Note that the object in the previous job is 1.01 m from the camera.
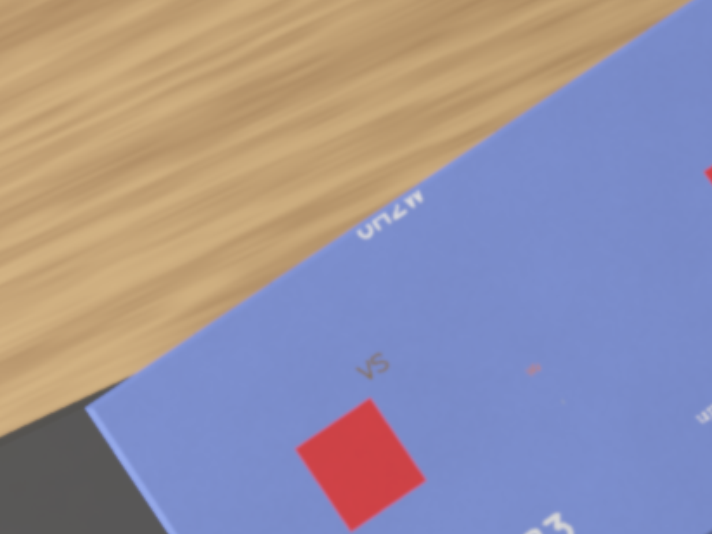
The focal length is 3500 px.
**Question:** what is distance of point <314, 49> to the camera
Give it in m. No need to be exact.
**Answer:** 1.49 m

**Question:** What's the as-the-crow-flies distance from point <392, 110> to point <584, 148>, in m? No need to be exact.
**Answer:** 1.07 m

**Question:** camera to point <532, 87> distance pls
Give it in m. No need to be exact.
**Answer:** 1.48 m

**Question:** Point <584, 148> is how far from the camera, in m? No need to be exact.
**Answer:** 0.41 m

